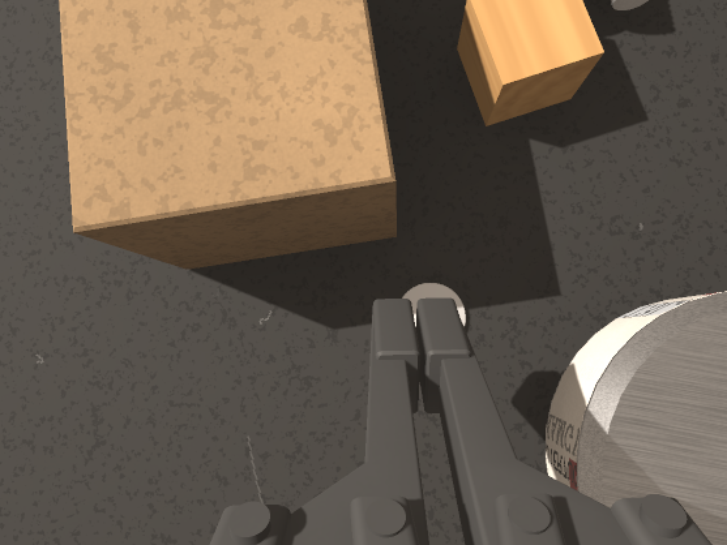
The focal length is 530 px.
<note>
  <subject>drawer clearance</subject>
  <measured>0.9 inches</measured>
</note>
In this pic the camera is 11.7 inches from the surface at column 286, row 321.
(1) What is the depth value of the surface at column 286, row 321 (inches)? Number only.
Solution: 11.7
